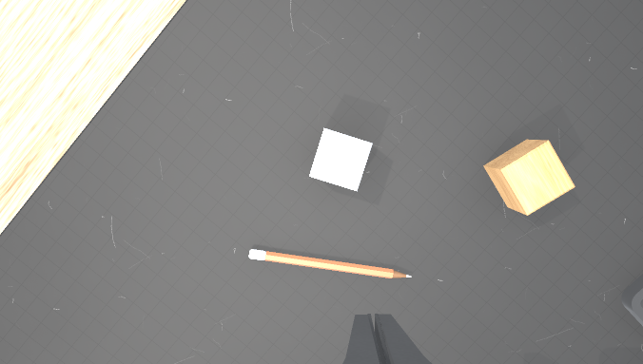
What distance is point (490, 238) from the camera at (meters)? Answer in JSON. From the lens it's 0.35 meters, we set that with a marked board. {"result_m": 0.35}
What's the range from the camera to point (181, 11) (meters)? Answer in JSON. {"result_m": 0.334}
